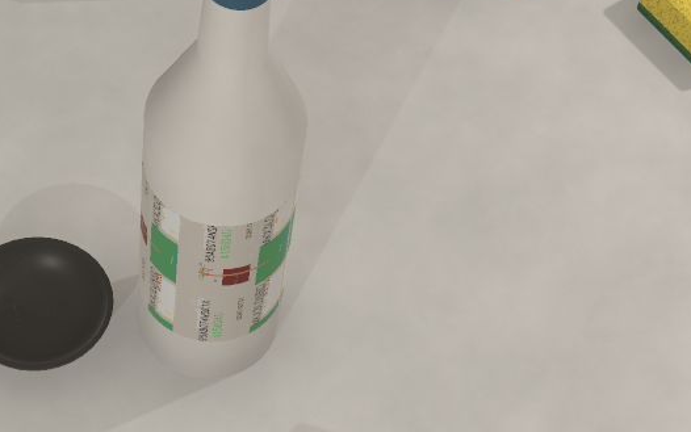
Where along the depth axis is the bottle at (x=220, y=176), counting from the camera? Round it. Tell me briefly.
Roughly 36 in.
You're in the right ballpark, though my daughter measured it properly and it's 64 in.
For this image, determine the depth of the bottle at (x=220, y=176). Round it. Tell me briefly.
64 in.
